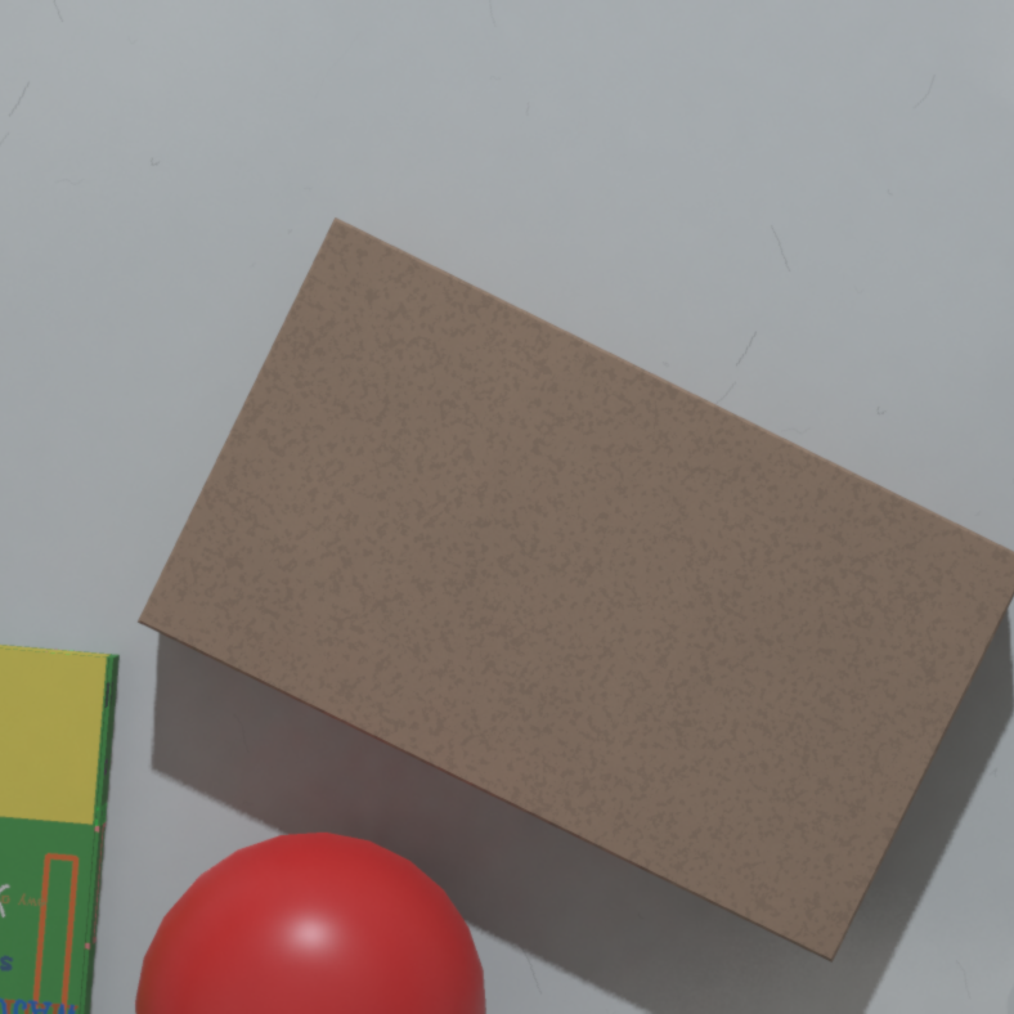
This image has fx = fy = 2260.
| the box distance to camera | 547 mm |
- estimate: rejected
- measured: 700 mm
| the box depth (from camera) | 700 mm |
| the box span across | 139 mm |
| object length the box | 240 mm |
